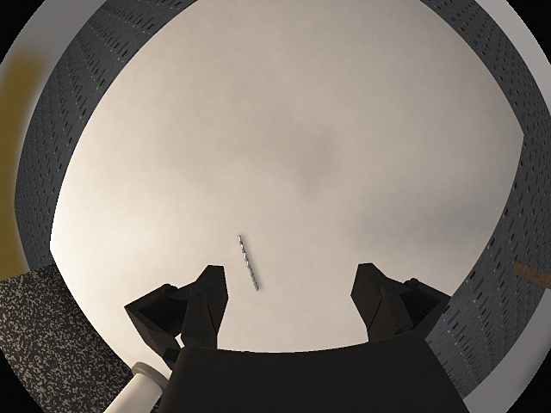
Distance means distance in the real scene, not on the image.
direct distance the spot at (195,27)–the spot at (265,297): 34.8 centimetres.
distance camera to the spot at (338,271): 17.1 centimetres.
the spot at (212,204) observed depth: 17.7 centimetres.
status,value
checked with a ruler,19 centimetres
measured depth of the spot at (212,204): 19 centimetres.
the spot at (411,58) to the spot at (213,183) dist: 30.3 centimetres.
